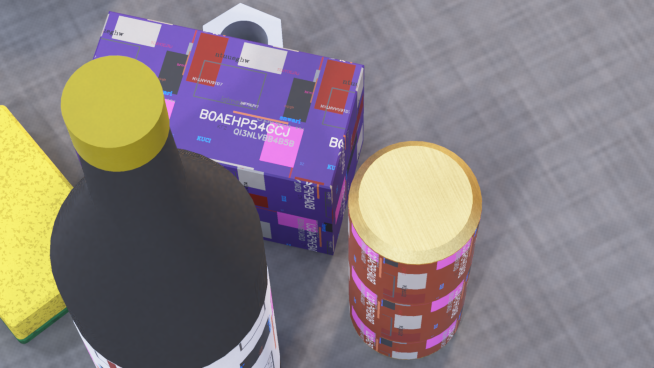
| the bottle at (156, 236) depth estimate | 0.528 m |
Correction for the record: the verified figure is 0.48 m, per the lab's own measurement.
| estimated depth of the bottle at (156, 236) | 0.48 m |
